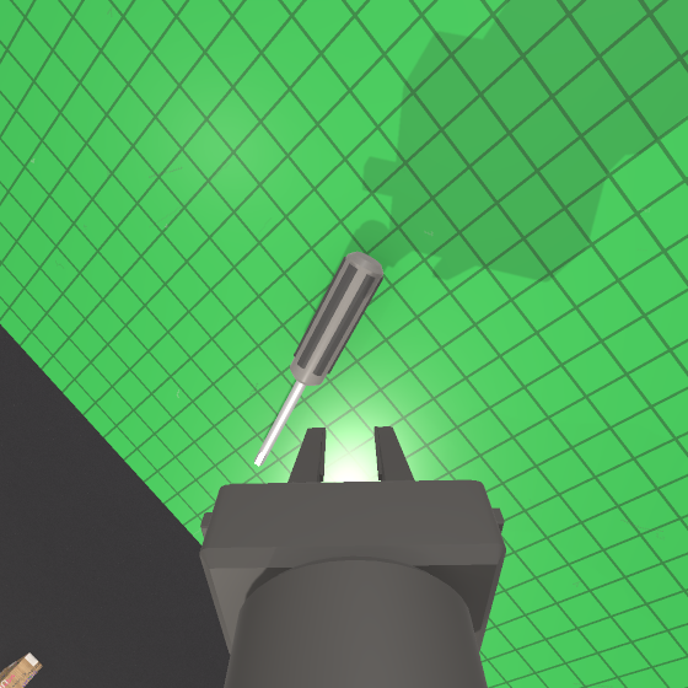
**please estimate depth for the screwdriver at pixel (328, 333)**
About 22.1 cm.

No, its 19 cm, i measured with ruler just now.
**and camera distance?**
19 cm.

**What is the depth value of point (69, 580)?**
About 159.4 cm.

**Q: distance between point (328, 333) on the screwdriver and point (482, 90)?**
About 11.1 cm.

